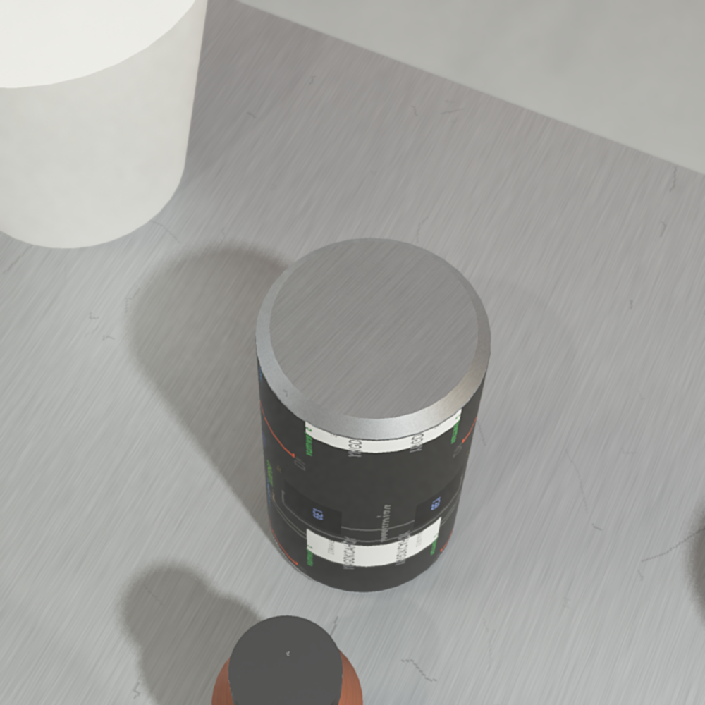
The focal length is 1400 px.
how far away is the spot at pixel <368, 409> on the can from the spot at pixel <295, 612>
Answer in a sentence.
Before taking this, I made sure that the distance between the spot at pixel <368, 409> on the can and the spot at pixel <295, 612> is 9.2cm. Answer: The straight-line distance between the spot at pixel <368, 409> on the can and the spot at pixel <295, 612> is 9.2cm.
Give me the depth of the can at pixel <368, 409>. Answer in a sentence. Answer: The distance between the lens and the can at pixel <368, 409> is 27.8cm.
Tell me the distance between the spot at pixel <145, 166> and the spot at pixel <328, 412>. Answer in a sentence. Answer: The direct distance between the spot at pixel <145, 166> and the spot at pixel <328, 412> works out to 13.1cm.
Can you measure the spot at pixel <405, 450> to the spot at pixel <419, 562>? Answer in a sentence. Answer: Measured in 3D, the distance from the spot at pixel <405, 450> to the spot at pixel <419, 562> is 6.8cm.
